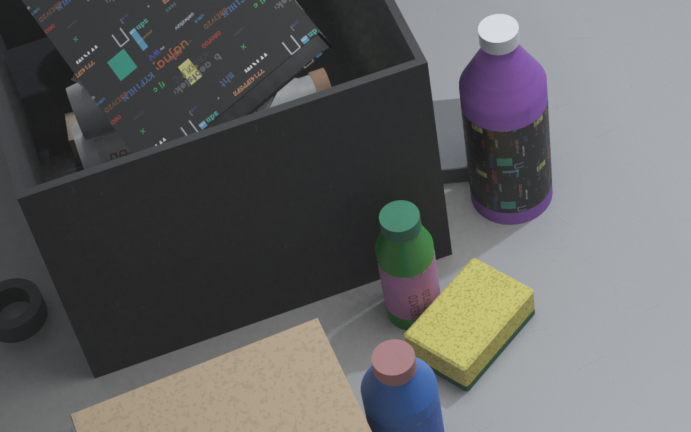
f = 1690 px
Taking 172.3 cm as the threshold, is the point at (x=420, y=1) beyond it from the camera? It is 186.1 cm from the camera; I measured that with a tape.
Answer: yes
